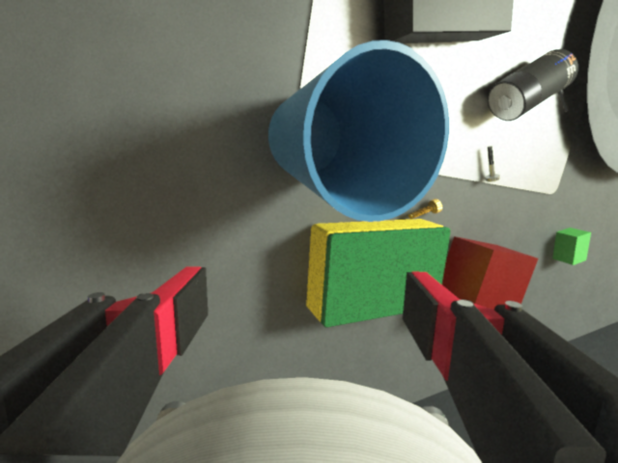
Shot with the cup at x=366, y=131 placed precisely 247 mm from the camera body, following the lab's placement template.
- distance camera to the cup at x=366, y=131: 247 mm
